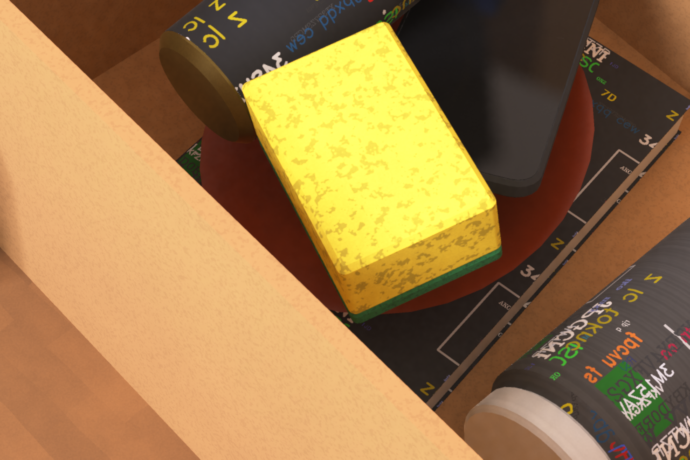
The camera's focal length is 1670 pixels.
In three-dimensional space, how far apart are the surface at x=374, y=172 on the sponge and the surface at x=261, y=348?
2.8 in
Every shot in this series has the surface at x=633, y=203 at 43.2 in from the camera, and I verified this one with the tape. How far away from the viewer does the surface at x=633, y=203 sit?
43.2 in
